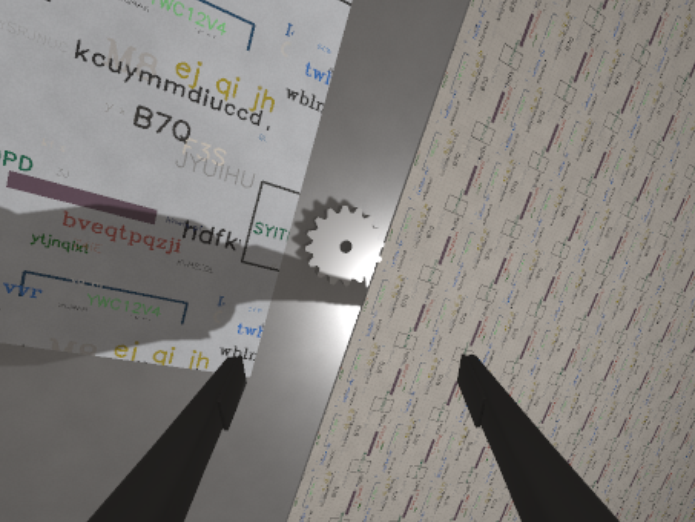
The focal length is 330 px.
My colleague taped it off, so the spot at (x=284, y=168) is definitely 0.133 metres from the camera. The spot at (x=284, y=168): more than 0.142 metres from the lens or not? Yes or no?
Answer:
No
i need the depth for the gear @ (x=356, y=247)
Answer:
0.137 metres
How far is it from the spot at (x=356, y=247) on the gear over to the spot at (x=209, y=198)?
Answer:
0.059 metres
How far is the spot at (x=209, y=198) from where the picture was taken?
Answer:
0.128 metres
